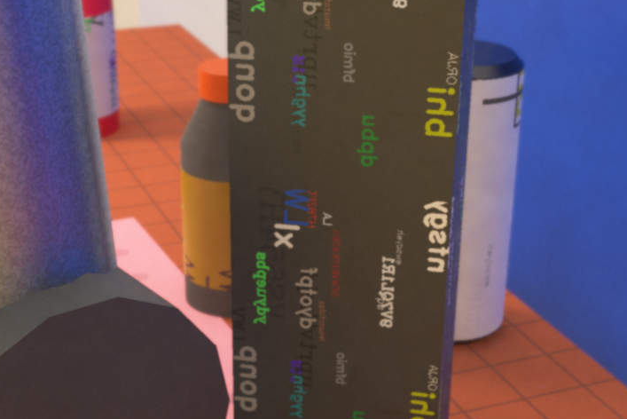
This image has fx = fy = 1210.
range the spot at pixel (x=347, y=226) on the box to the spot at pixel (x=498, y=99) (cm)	17
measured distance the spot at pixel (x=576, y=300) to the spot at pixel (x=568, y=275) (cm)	2
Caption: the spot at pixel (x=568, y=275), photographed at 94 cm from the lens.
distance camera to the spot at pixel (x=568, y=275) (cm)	94
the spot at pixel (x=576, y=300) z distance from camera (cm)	93
